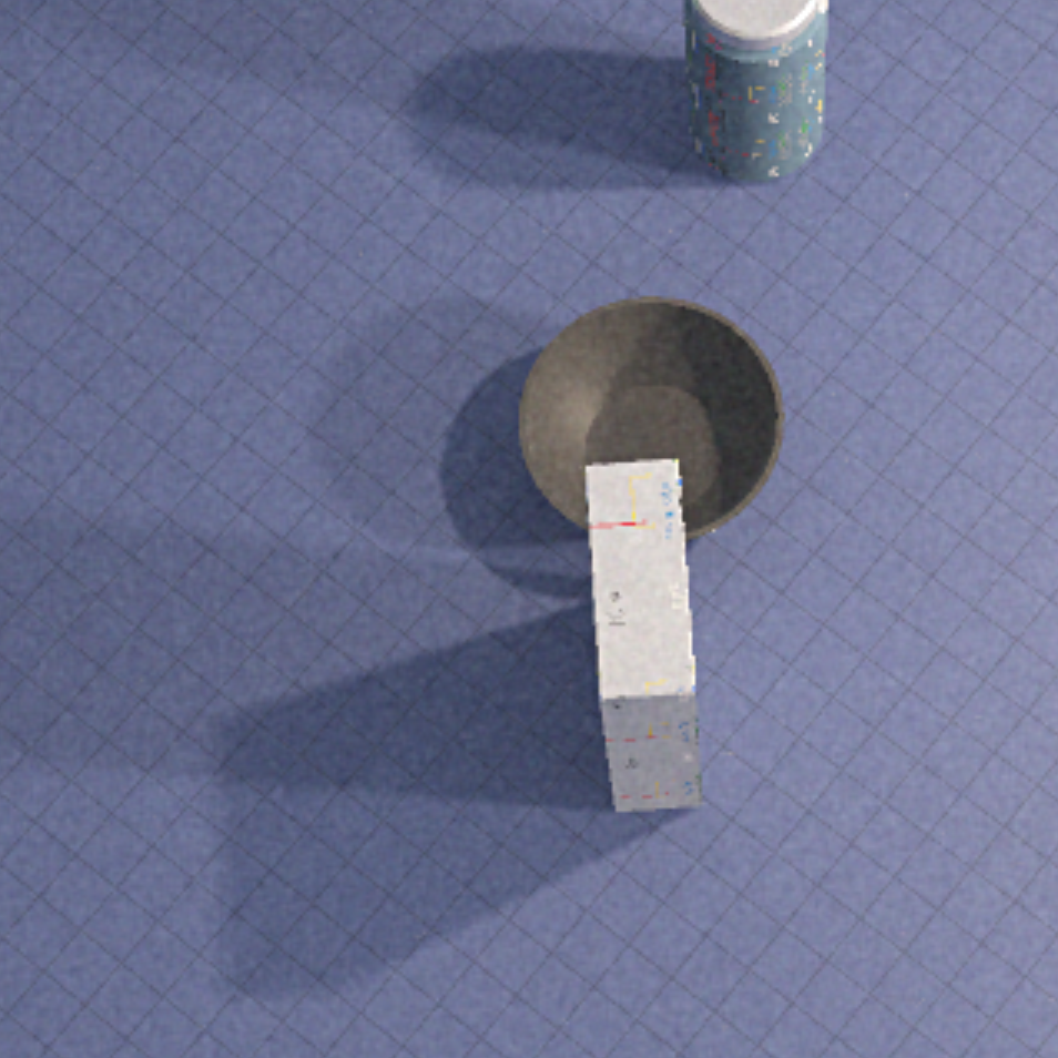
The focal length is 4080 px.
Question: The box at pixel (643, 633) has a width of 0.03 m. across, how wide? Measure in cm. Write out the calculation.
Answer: Real size ≈ 3.0 cm (given)
Answer: 3.0 cm
